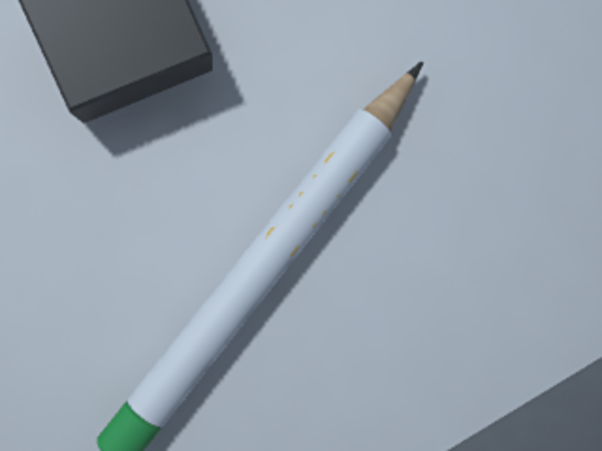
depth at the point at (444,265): 21 centimetres.
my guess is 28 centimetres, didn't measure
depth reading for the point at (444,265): 21 centimetres.
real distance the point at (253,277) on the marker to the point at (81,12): 8 centimetres.
